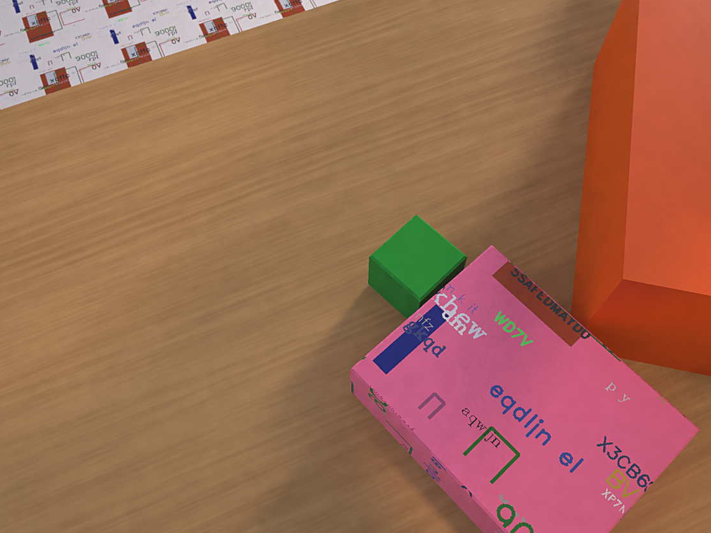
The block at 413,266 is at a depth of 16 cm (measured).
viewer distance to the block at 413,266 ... 16 cm.
